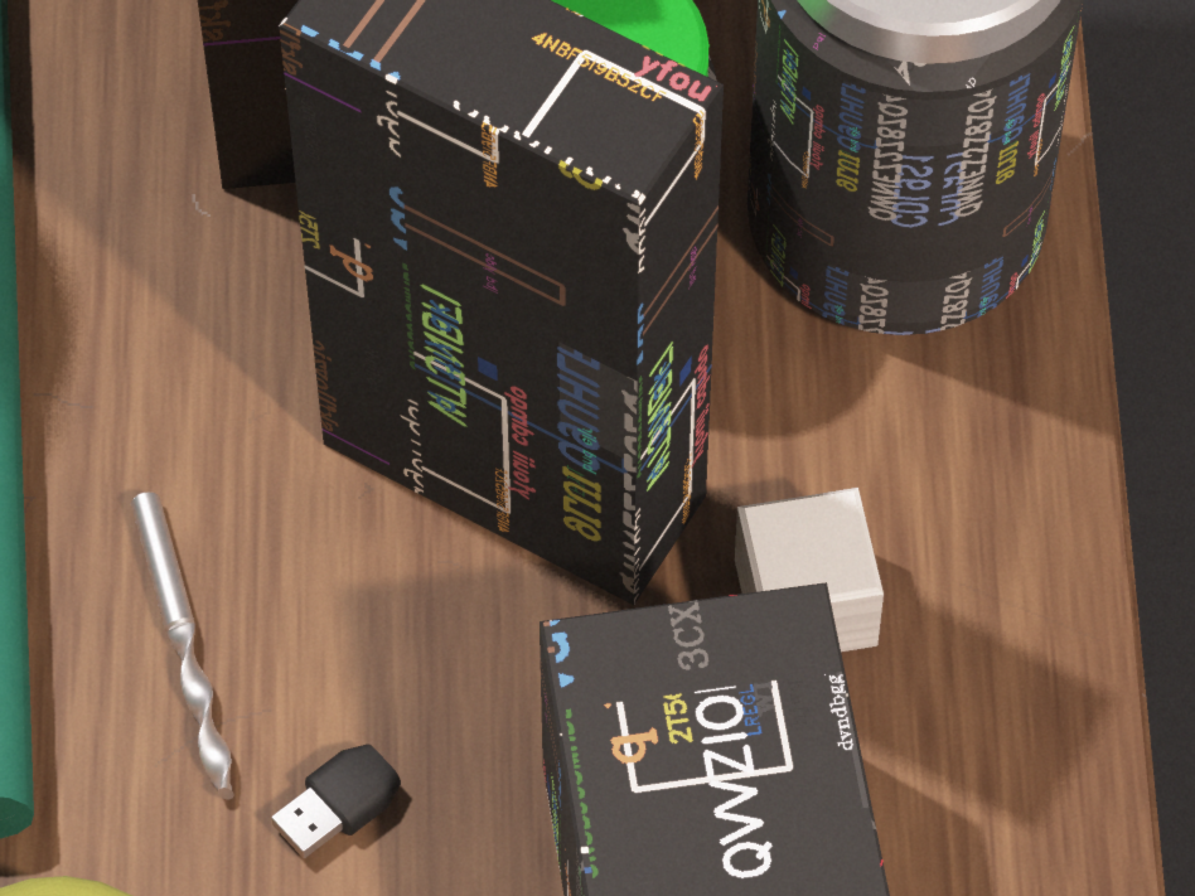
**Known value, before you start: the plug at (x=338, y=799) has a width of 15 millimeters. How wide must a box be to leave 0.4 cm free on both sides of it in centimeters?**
2.3 cm.

